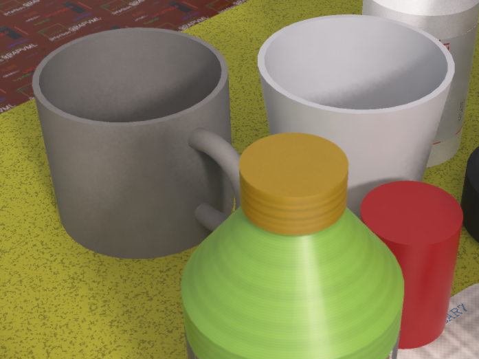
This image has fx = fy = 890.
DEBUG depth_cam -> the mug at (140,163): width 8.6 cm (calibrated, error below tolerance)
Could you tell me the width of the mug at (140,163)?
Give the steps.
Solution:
Physical span ~ 8.6 cm (your figure)
There's nothing to calculate: the width is 8.6 cm.
